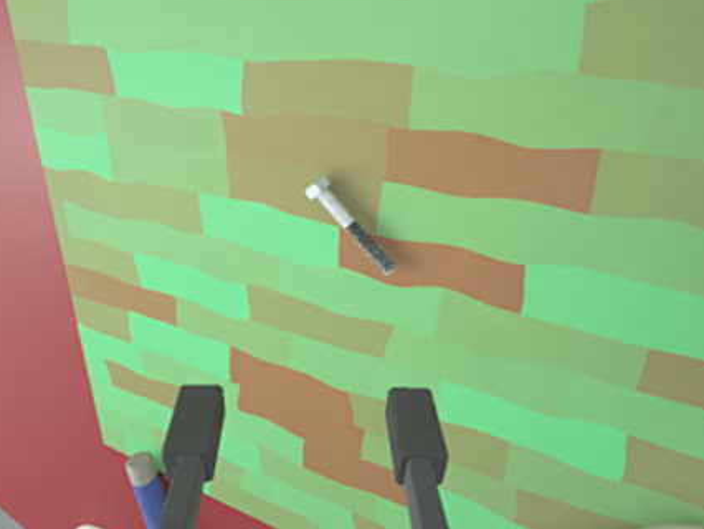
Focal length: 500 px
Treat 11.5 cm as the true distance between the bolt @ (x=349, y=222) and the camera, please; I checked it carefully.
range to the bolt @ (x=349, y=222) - 11.5 cm
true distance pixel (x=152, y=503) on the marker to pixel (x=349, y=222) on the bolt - 15.7 cm
